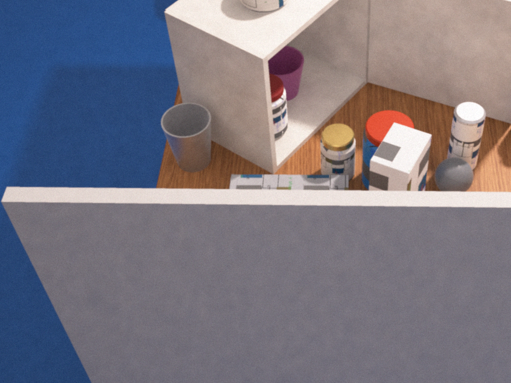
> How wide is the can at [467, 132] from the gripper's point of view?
approximately 5 cm
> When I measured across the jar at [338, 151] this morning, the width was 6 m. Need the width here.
That 6 m doesn't fit this picture. I'd estimate 6 cm.
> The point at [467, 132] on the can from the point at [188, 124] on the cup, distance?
approximately 50 cm
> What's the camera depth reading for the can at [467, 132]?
approximately 135 cm
